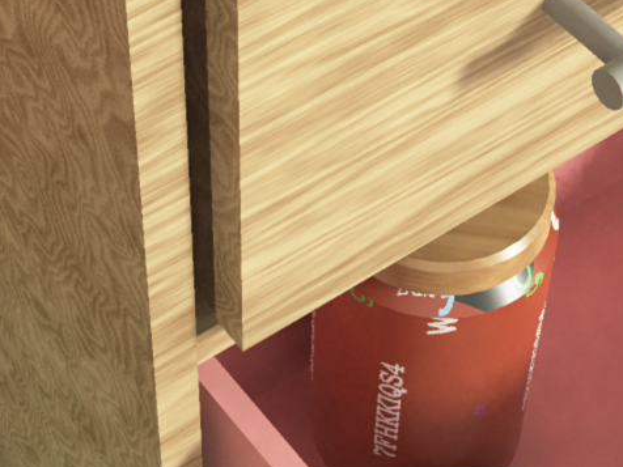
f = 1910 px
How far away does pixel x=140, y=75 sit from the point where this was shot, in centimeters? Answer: I'd say 40 centimeters.
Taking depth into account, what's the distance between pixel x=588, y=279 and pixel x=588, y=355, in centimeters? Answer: The distance is about 3 centimeters.
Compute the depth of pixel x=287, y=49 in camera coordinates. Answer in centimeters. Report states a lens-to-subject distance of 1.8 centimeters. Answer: It looks closer to 41 centimeters, so I'd double-check that 1.8 centimeters.
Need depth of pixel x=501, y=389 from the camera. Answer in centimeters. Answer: It's roughly 59 centimeters from the lens.
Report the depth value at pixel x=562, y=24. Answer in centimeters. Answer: Depth: 46 centimeters.
